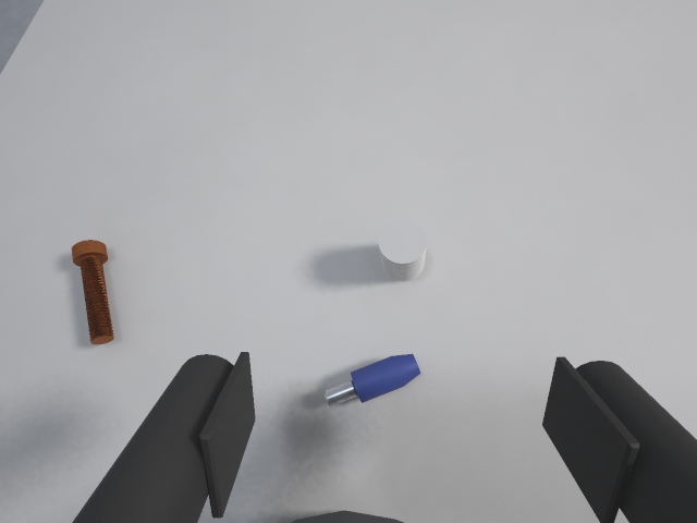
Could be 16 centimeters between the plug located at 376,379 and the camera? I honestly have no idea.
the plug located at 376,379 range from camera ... 13 centimeters
